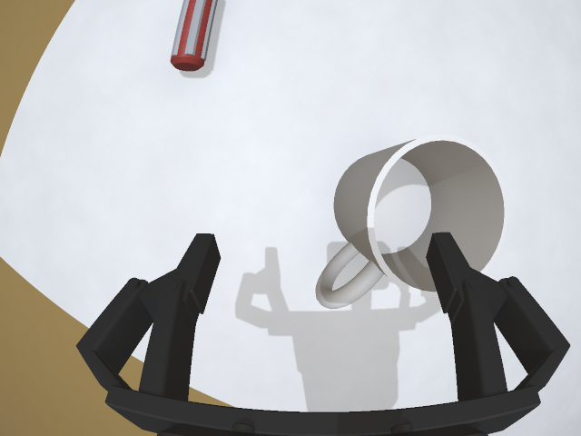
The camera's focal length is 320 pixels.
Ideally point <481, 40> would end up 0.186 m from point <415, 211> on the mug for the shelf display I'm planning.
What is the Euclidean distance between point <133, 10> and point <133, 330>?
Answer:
0.246 m
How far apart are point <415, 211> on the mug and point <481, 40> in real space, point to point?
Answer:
0.167 m
